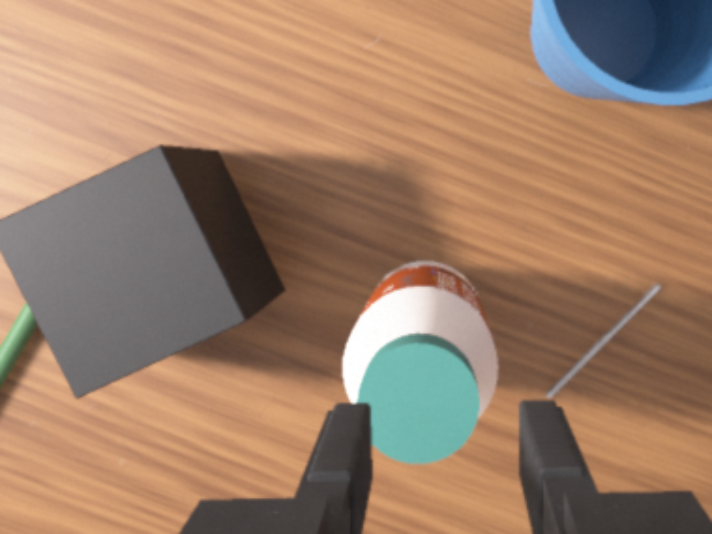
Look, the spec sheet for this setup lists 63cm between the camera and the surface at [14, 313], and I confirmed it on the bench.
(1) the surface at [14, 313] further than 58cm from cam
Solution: yes
